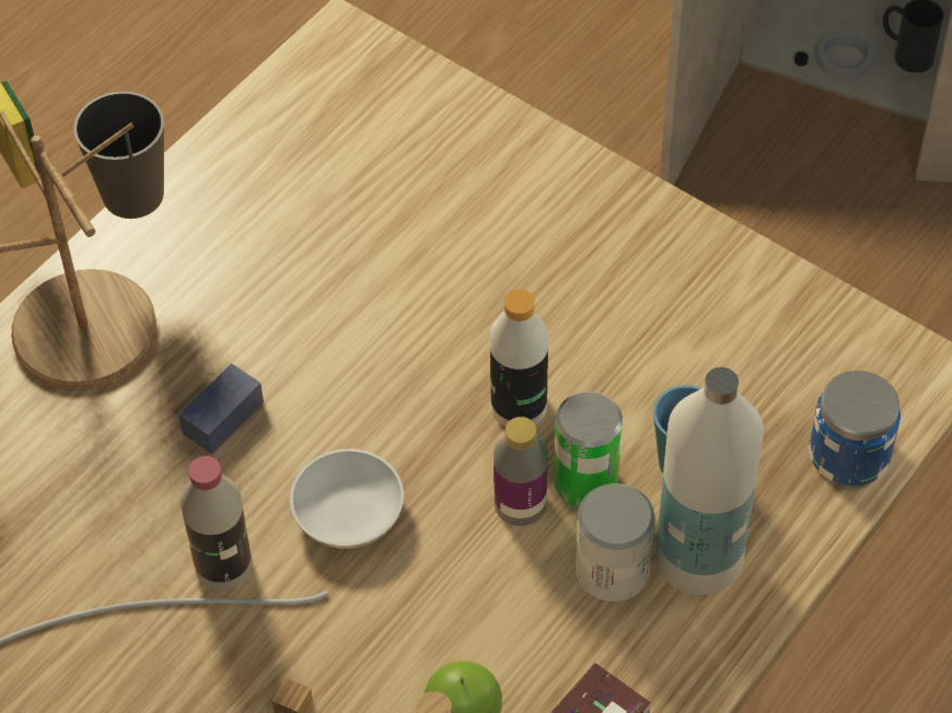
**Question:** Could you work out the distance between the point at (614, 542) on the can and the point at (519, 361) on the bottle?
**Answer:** about 0.22 meters

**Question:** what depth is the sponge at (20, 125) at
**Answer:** about 2.4 meters

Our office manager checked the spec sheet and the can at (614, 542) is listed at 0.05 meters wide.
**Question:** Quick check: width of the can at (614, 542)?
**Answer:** 0.05 meters

